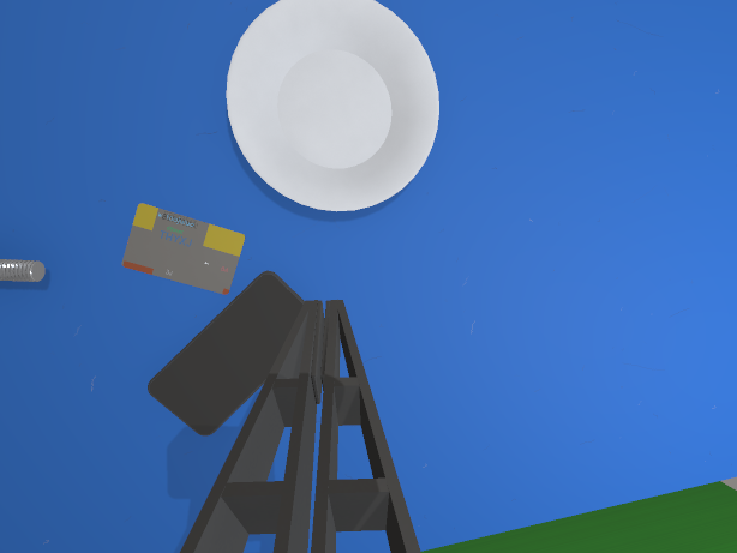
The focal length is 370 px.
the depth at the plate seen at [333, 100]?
12.1 in.
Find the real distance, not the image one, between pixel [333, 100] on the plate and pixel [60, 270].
That's roughly 10.2 in.
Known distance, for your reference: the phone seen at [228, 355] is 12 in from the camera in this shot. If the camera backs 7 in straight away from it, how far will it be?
Going by the figure you gave, it's 19 in.
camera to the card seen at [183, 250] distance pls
The camera is 11.7 in from the card seen at [183, 250].
